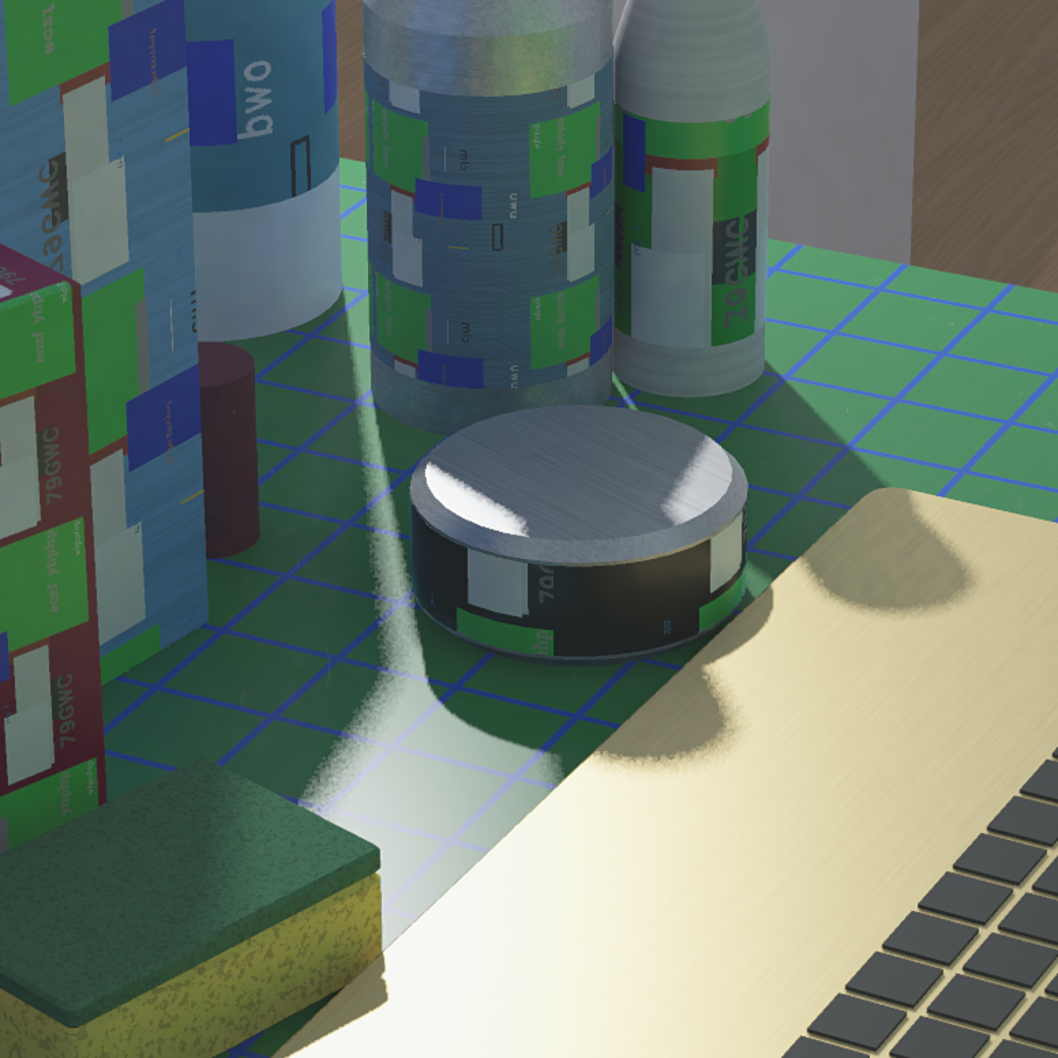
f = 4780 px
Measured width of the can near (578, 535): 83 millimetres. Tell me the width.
83 millimetres
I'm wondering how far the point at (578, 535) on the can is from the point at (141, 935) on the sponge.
203 millimetres
